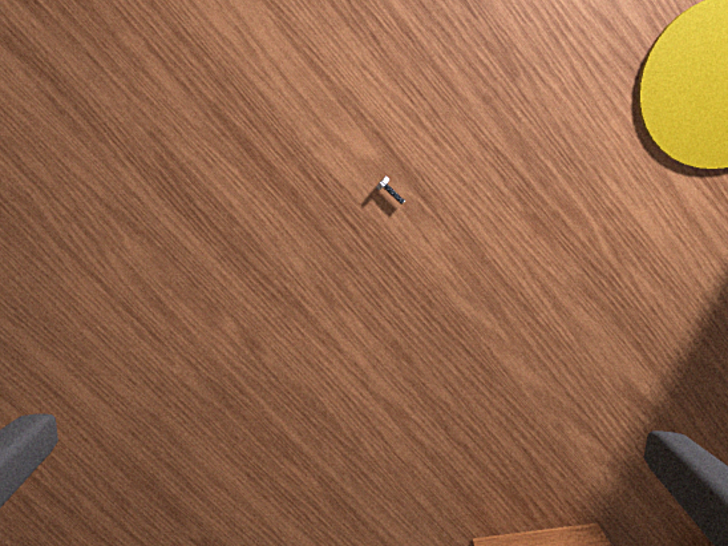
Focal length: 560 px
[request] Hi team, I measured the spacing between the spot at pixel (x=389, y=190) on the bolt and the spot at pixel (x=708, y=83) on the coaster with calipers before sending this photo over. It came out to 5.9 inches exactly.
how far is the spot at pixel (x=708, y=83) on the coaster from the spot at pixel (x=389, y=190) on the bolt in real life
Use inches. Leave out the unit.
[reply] 5.9
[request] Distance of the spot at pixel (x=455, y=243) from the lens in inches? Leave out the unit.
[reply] 11
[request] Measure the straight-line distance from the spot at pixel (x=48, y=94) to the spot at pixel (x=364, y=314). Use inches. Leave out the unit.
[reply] 7.3
